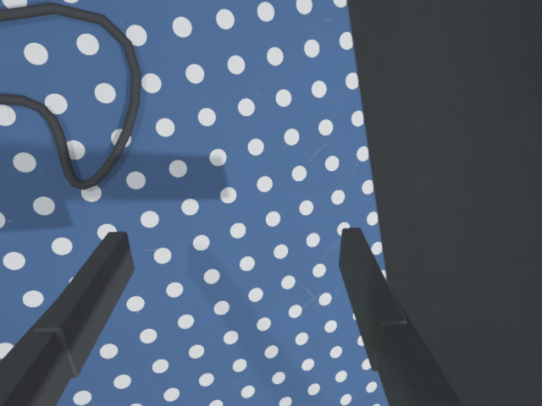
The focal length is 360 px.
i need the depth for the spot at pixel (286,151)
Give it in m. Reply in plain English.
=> It's about 0.162 m away.
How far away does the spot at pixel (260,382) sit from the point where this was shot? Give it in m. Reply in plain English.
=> Around 0.186 m.
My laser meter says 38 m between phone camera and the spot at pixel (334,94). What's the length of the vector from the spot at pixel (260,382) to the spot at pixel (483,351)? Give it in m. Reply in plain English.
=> Looks like 1.359 m.
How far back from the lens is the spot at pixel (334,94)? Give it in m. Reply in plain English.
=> I think there's been a mix-up: it looks like 0.163 m, not 38 m.
